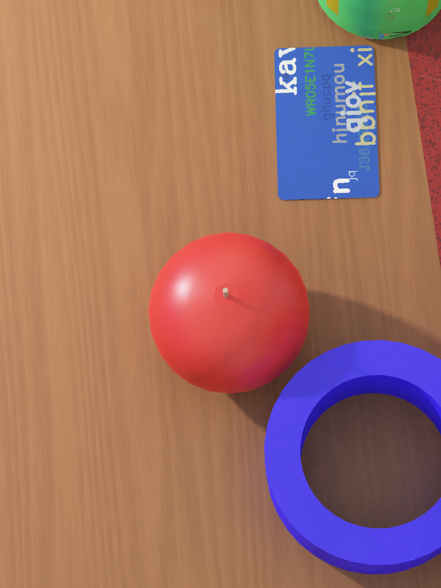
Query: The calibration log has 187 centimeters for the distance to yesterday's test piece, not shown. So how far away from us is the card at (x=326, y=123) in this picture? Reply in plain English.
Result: The card at (x=326, y=123) sits 102 centimeters from the camera.
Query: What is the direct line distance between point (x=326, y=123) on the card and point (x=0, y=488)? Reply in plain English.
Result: Going straight from point (x=326, y=123) on the card to point (x=0, y=488) covers 26 centimeters.
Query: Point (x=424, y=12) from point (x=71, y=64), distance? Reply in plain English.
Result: Point (x=424, y=12) and point (x=71, y=64) are 19 centimeters apart.
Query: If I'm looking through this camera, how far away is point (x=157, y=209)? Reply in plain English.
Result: The distance from the camera to point (x=157, y=209) is 101 centimeters.
